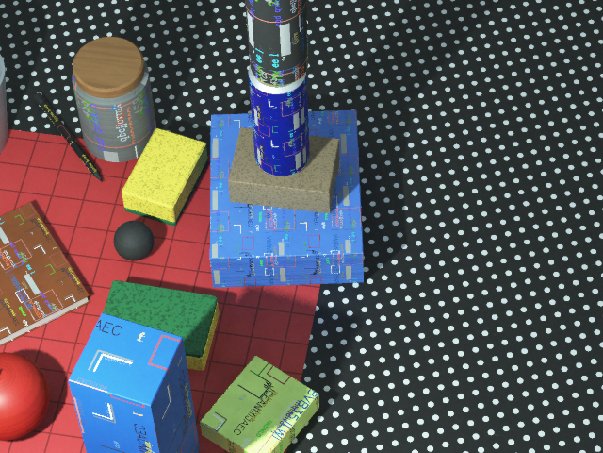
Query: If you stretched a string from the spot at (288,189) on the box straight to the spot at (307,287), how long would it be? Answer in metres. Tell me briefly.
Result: 0.1 metres or so.
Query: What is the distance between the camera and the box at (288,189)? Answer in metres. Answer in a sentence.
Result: It's 1.81 metres away.
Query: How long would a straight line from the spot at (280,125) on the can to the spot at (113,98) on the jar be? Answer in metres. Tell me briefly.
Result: About 0.2 metres, straight-line.
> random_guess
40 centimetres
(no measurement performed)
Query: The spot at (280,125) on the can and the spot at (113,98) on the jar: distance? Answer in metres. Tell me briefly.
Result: Roughly 0.2 metres in a straight line.
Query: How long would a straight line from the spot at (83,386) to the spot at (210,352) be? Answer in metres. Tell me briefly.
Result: 0.26 metres
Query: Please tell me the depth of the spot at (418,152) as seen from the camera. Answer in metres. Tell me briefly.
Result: 1.94 metres.
